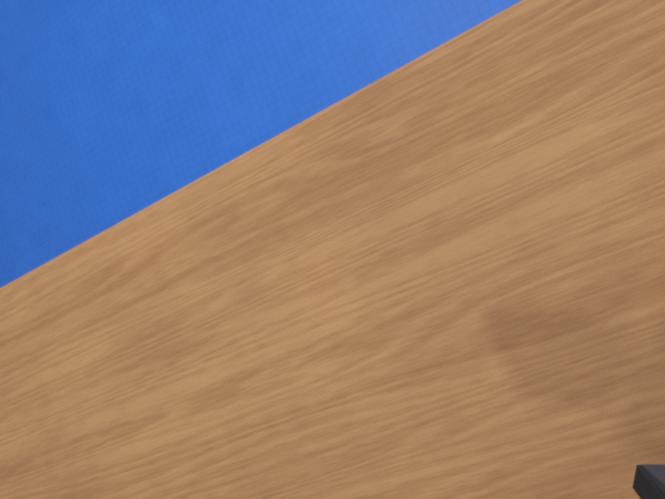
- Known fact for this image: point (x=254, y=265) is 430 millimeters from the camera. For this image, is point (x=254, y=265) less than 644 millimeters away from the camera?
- yes
